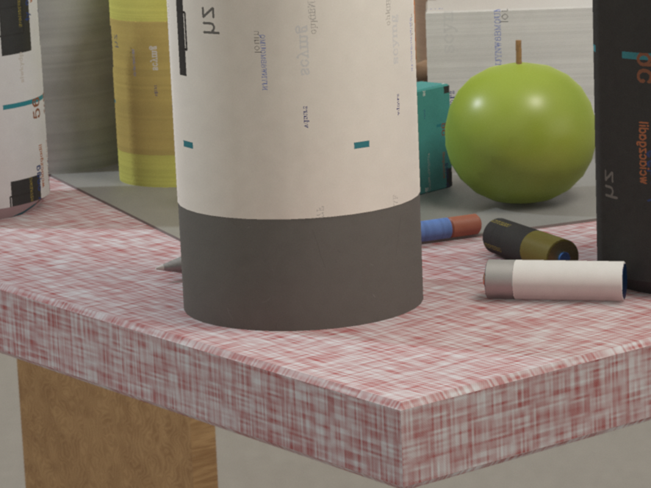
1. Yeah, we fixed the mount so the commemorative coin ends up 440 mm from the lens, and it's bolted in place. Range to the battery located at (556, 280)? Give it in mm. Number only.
876
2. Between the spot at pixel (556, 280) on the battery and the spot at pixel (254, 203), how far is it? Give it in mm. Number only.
114
